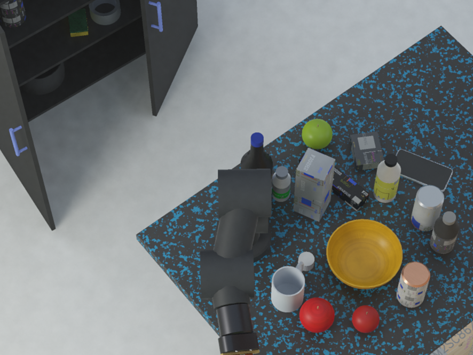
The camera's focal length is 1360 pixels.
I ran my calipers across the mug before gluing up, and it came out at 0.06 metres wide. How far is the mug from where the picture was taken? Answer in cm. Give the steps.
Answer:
Actual size = 6.0 cm (given)
Opposite edges: (272, 286), (304, 286)
Apparent size = 304 − 272 = 32 px
Distance = focal length × actual size / apparent size = 1360 × 6.0 / 32 = 255.0 cm
